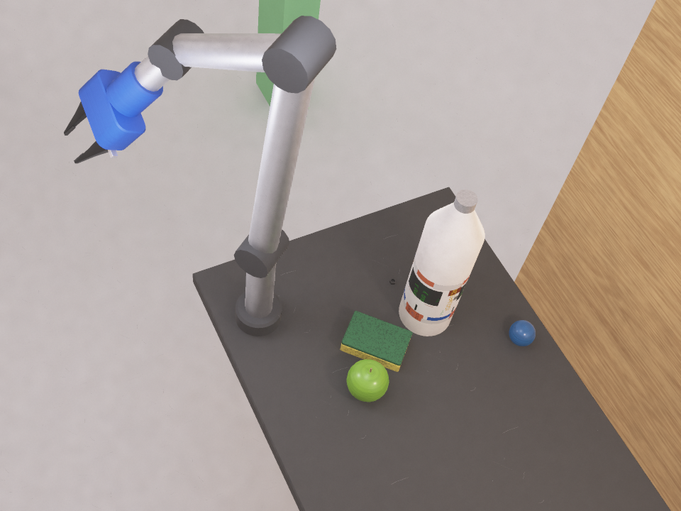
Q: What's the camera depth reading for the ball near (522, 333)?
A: The distance from the camera to the ball near (522, 333) is 1.4 m.
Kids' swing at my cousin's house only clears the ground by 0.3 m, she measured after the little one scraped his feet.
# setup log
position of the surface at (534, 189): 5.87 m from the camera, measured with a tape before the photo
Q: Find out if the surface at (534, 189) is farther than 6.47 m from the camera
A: Nope.
